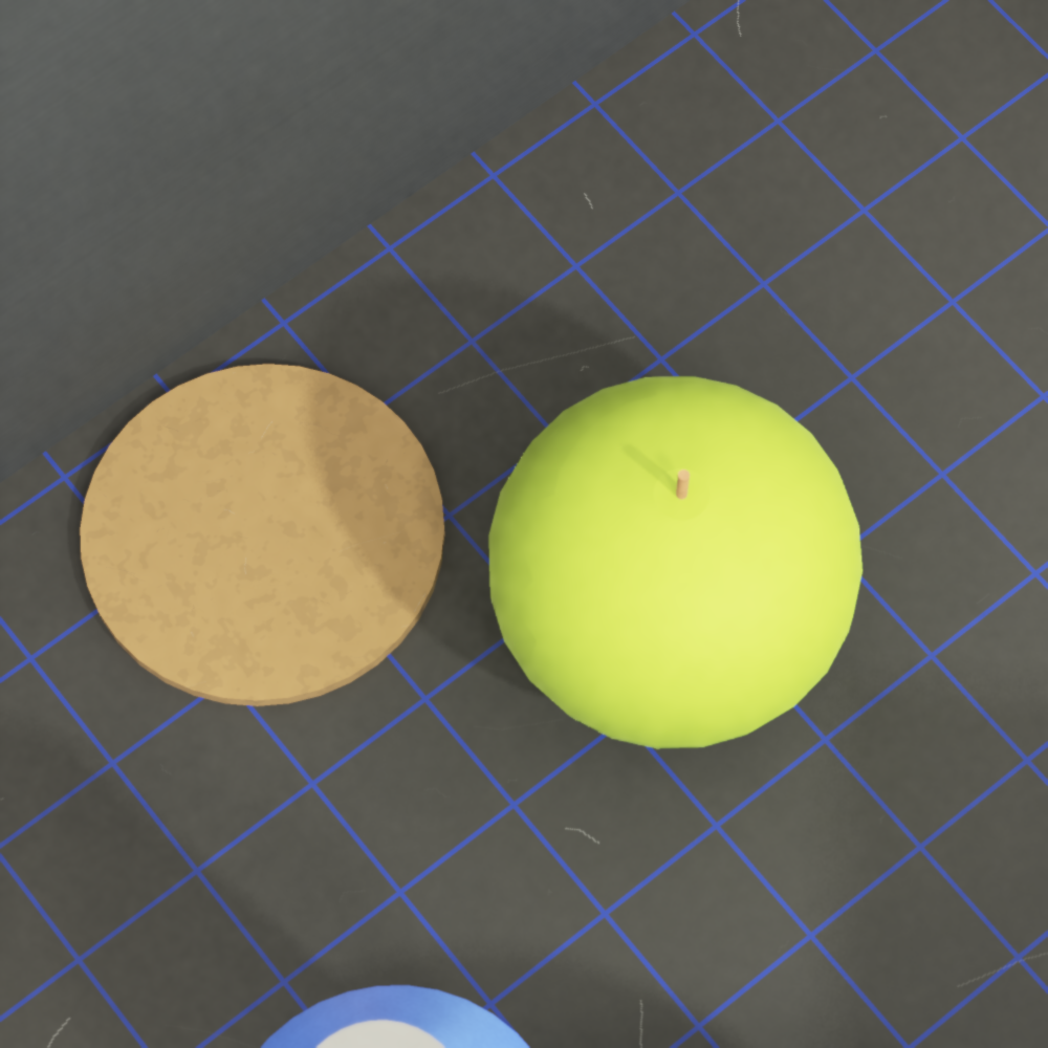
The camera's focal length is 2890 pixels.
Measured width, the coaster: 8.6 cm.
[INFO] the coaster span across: 8.6 cm.
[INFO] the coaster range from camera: 68.5 cm.
